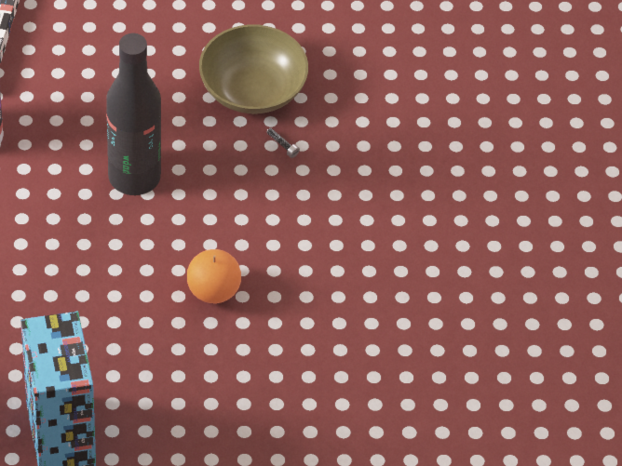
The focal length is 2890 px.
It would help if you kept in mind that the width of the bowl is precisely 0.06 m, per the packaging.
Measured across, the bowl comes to 0.06 m.
